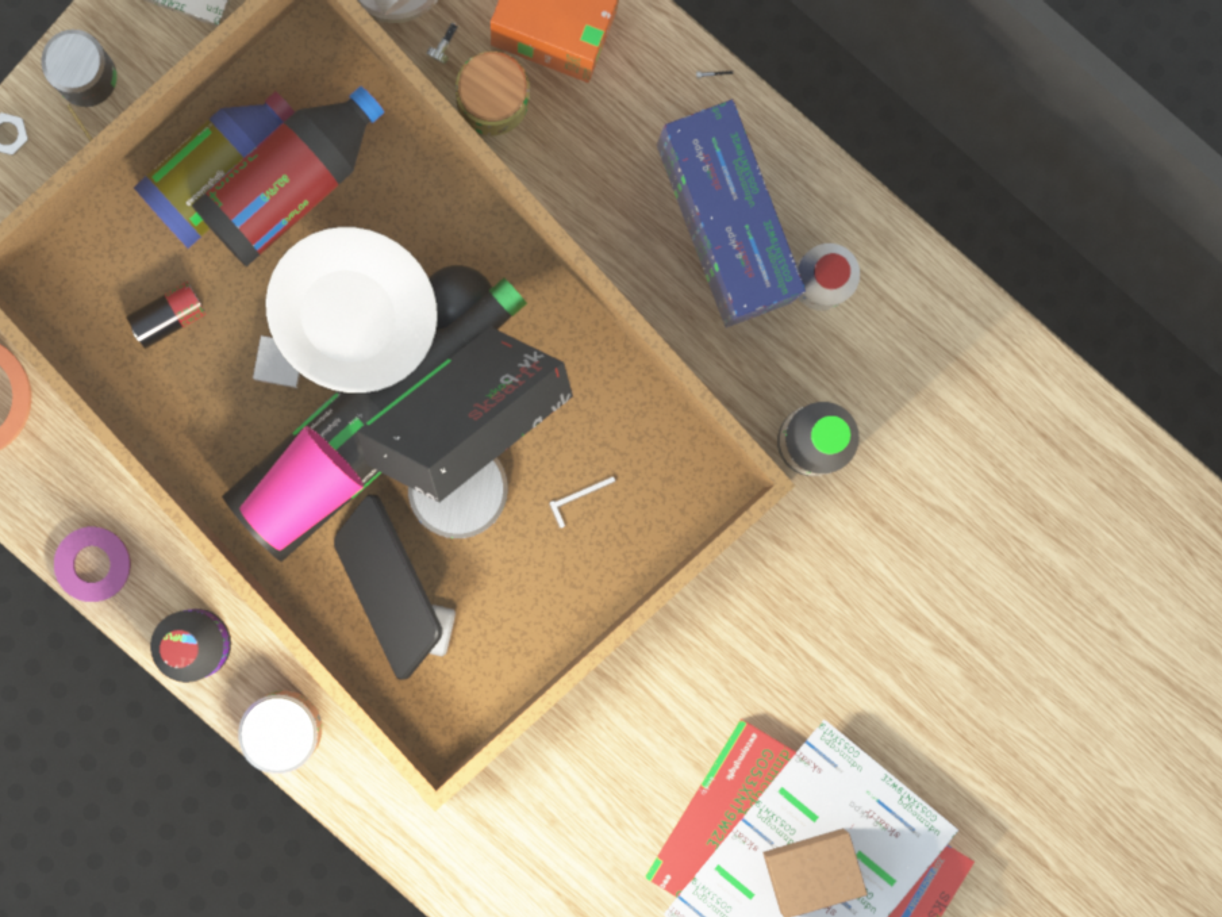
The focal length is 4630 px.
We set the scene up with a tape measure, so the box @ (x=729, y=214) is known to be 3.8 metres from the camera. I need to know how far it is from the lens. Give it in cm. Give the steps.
Distance = 380.0 cm (given)
No estimate is needed, so the answer is 380.0 cm.
